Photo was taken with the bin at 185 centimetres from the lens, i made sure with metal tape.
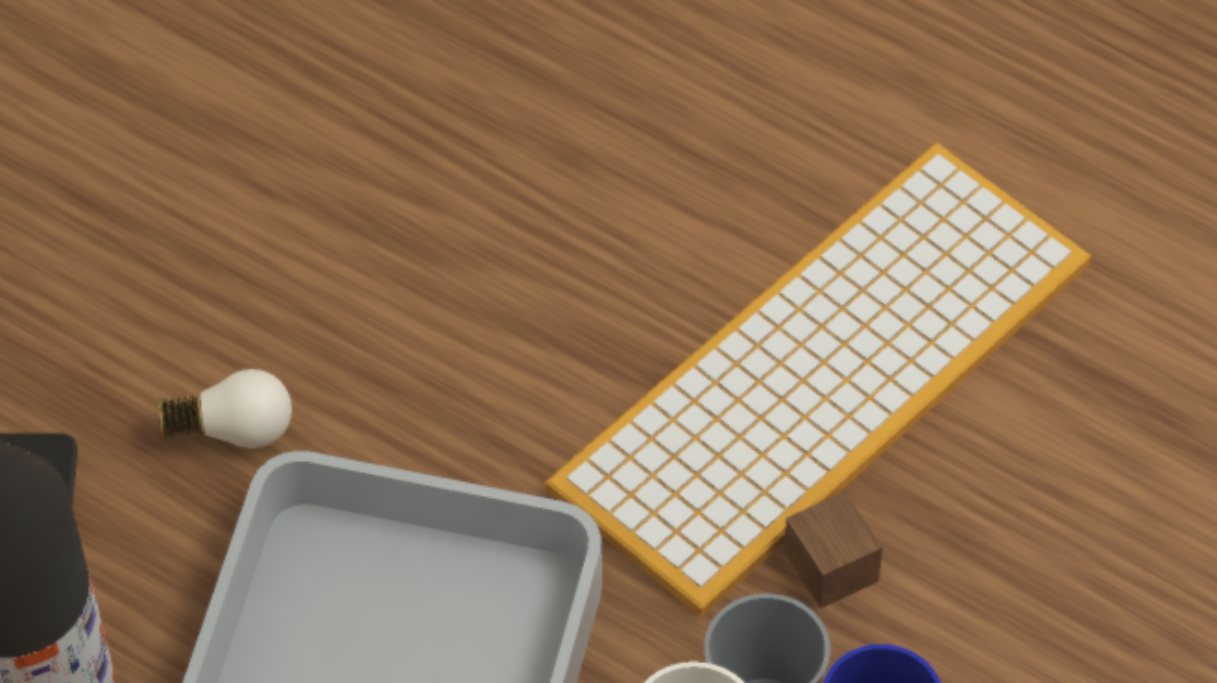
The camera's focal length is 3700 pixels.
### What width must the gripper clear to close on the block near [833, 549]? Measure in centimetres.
about 4 centimetres

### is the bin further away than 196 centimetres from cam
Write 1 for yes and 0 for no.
0

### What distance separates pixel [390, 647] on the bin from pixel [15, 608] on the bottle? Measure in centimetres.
about 24 centimetres

